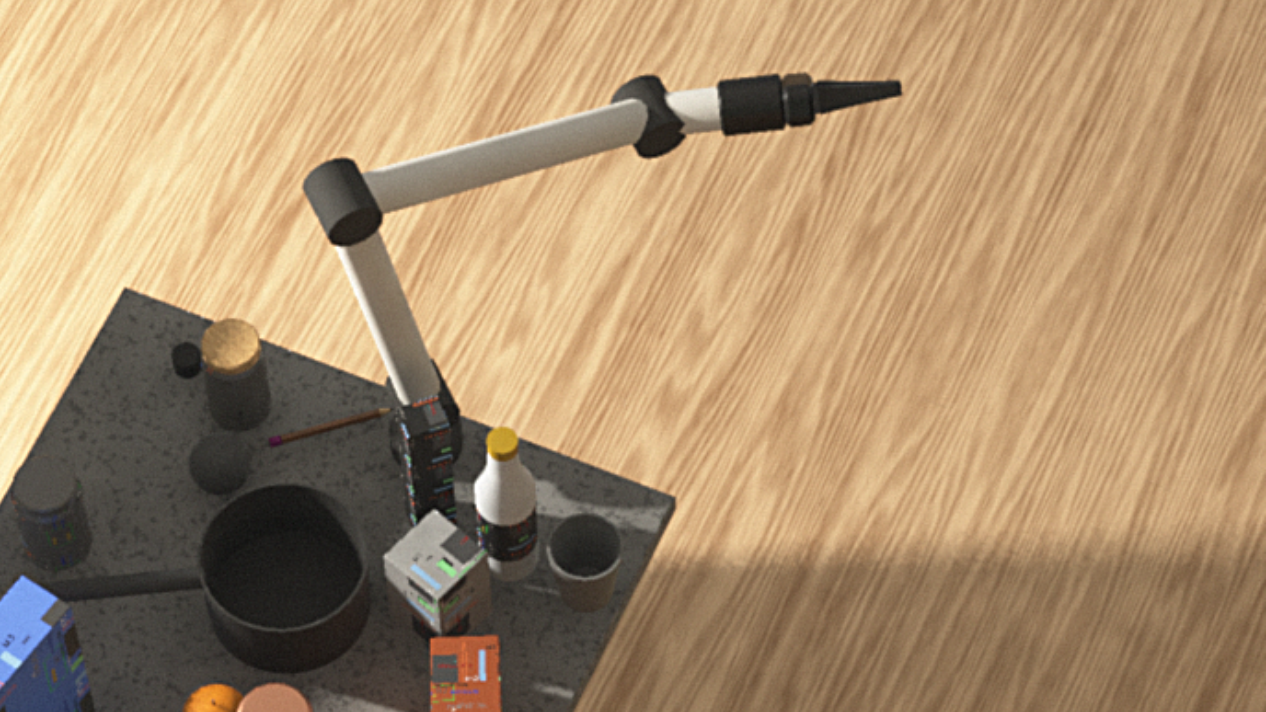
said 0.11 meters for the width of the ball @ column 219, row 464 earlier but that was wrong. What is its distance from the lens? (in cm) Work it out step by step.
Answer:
Physical span ≈ 6.1 cm
Edges: (190, 463), (251, 463)
Span in pixels = 251 - 190 = 61 px
Focal length ≈ 4760 px
Depth = focal length * physical span / span in pixels = 4760 * 6.1 / 61 = 476.0 cm
